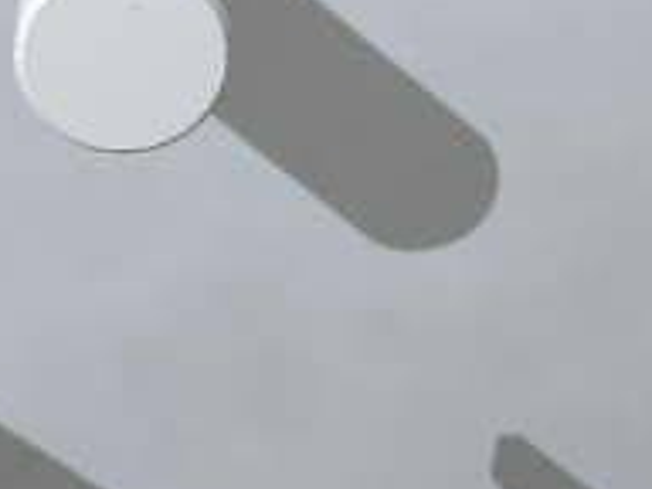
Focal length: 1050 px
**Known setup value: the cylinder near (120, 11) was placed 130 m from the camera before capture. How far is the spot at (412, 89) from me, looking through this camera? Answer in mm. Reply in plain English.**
About 208 mm from the camera.

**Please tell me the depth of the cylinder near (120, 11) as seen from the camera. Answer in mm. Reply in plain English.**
130 m can't be right. It looks like about 128 mm.

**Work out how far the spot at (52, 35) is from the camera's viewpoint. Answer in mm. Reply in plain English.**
Depth: 128 mm.

